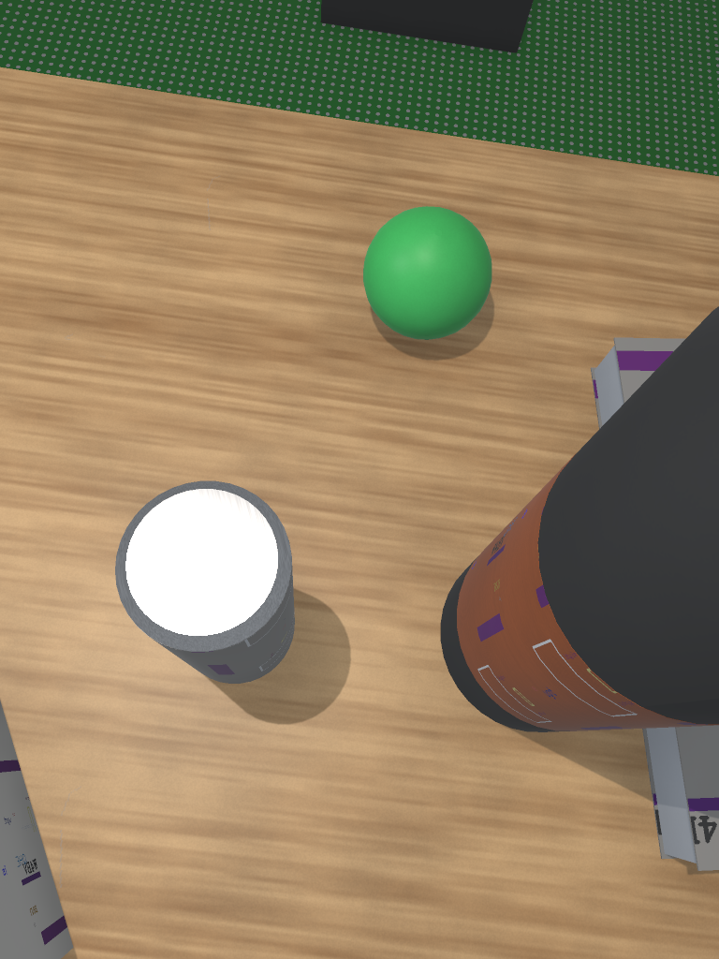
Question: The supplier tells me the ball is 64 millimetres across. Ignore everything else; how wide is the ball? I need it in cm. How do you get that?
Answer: True size: about 6.4 cm (given)
There's nothing to calculate: the width is 6.4 cm.
